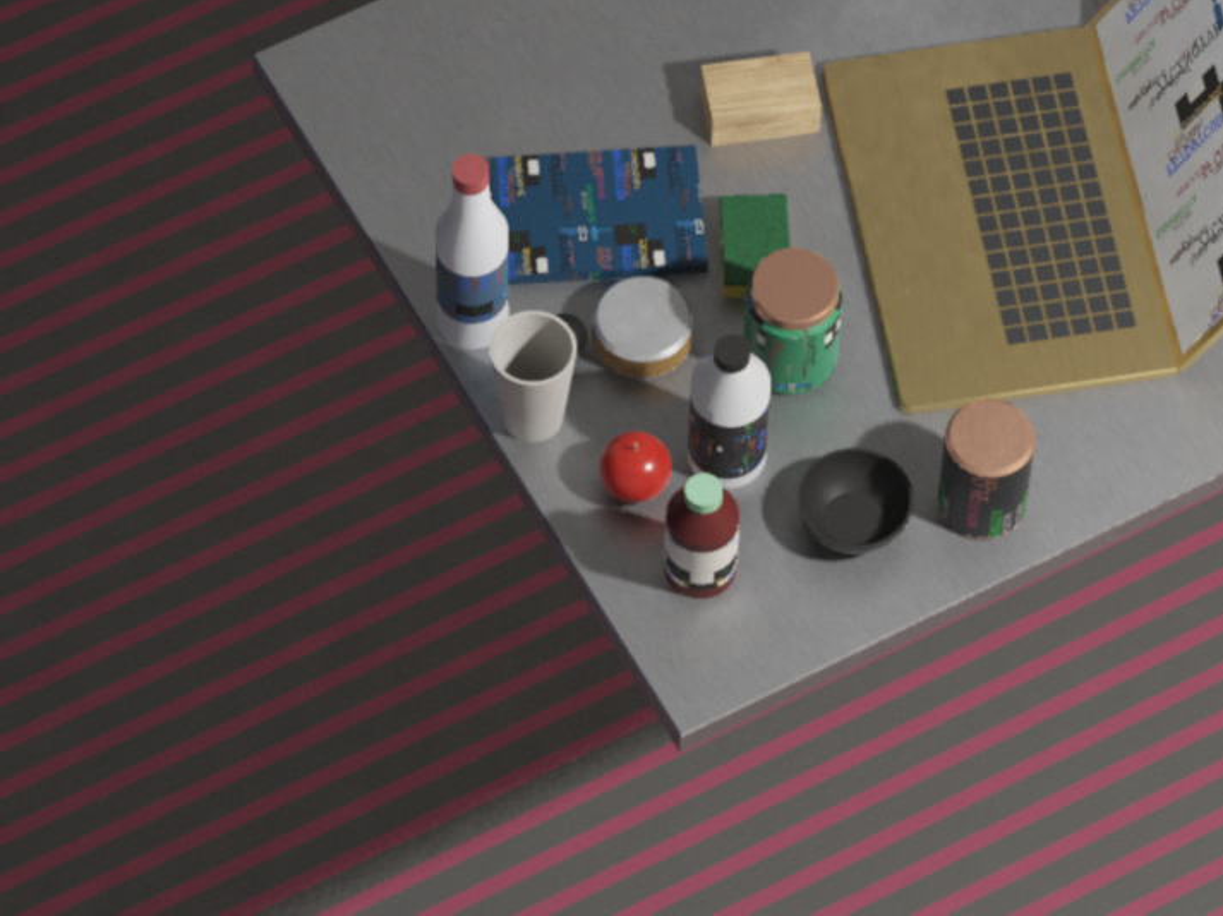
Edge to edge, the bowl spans 0.1 metres.
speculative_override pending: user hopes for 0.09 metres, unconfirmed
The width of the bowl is 0.1 metres.
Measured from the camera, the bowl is 5.1 metres away.
